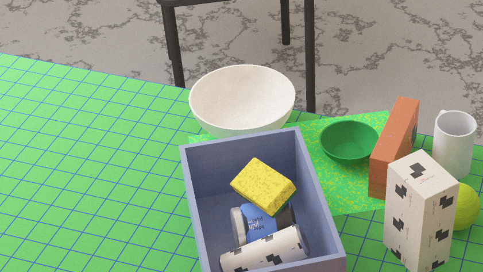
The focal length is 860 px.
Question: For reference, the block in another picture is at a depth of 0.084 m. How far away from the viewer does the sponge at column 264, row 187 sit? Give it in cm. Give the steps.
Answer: True span ~ 6.2 cm
Opposite edges: (253, 203), (275, 171)
Span in the image = sqrt((275 - 253)**2 + (203 - 171)**2) = 39 px
Depth = focal length * true span / span in the image = 860 * 6.2 / 39 = 136.7 cm
